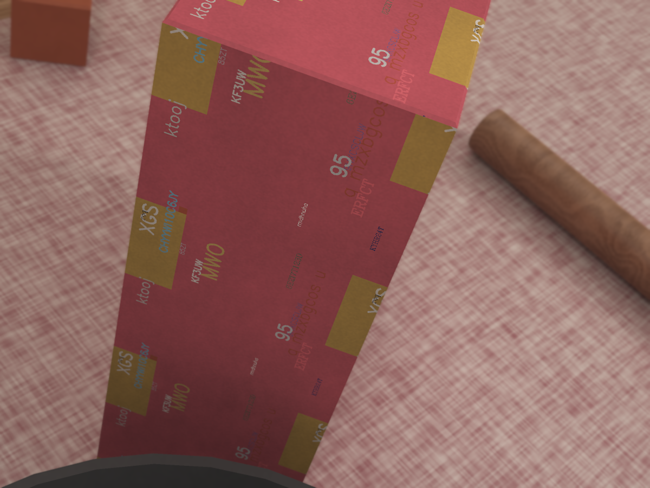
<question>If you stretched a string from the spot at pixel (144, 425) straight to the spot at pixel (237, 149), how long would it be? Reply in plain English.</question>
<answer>Approximately 11.9 centimetres.</answer>
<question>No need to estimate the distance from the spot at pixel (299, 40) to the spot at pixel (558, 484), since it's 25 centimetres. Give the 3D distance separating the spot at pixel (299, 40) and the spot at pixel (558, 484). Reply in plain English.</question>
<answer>I'll go with the given 25 centimetres.</answer>
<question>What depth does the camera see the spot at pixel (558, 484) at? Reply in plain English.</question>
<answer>That's 40.3 centimetres.</answer>
